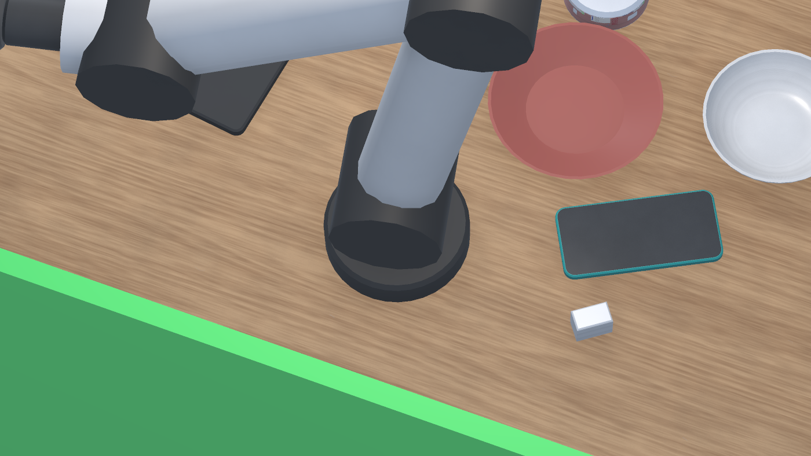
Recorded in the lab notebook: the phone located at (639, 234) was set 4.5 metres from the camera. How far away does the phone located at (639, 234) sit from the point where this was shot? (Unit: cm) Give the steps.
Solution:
Depth = 450.0 cm, as given
So the depth is 450.0 cm.
